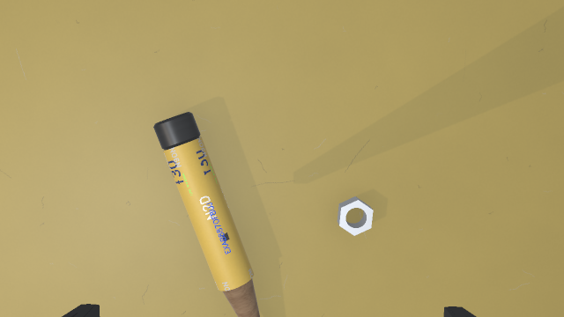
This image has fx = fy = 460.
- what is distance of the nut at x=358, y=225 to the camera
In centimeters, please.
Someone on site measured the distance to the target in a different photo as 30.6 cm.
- 18.4 cm
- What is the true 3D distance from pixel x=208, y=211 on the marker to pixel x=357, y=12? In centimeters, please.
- 9.6 cm
